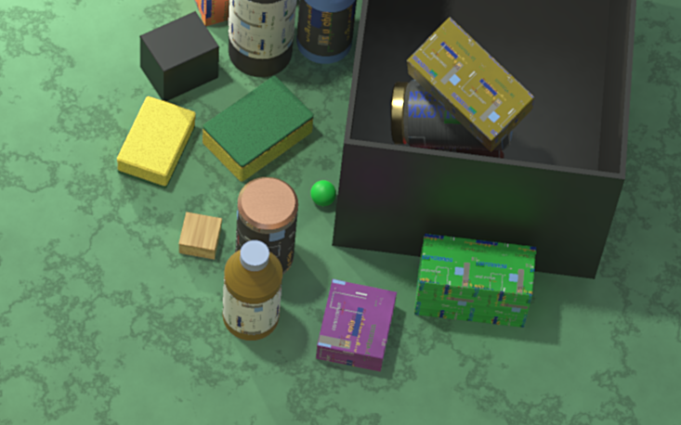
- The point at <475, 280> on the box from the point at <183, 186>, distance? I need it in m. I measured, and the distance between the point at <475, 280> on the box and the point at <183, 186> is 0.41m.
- It comes to 0.41m.
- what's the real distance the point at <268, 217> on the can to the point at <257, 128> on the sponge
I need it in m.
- 0.21m
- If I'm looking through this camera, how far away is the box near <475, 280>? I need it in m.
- 3.11m from the camera.
